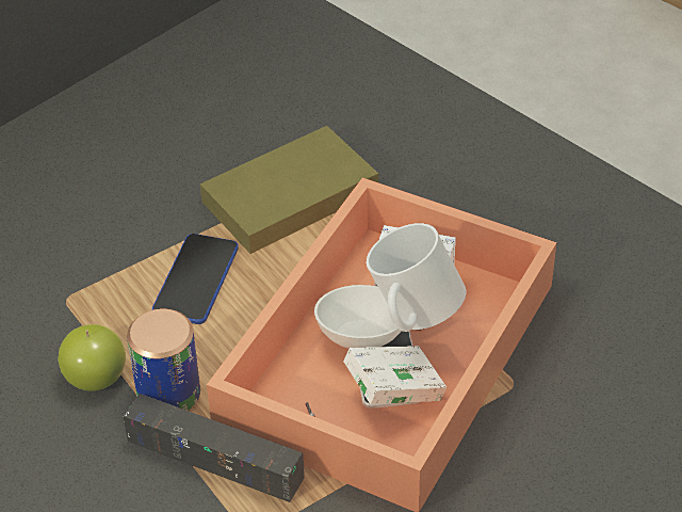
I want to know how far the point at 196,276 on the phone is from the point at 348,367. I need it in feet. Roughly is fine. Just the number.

1

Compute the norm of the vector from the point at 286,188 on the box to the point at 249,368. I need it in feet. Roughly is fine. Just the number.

1

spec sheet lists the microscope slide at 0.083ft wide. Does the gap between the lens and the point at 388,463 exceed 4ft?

Yes

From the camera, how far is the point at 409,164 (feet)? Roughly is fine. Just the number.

7

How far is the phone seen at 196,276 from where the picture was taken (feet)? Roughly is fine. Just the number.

6

